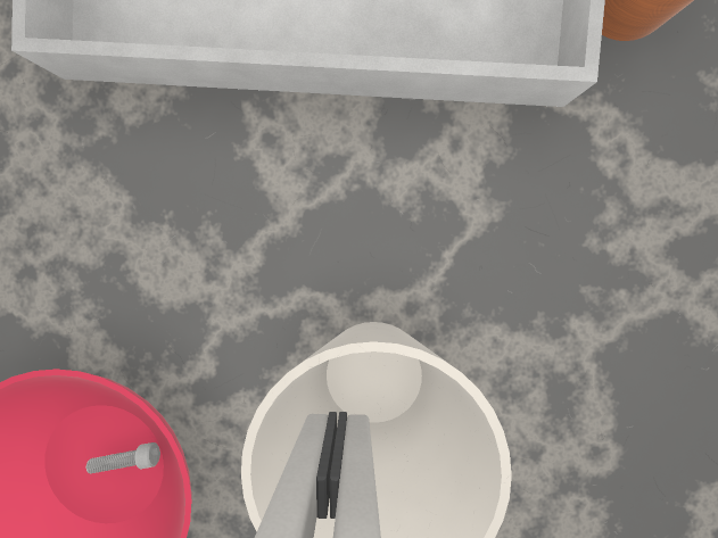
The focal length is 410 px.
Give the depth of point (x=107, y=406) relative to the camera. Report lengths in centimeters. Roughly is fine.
23 centimeters
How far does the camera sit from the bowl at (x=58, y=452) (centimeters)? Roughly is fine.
23 centimeters
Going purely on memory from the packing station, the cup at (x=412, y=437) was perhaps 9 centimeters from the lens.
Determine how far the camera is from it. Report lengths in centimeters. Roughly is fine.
20 centimeters
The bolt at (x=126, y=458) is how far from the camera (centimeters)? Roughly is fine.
22 centimeters
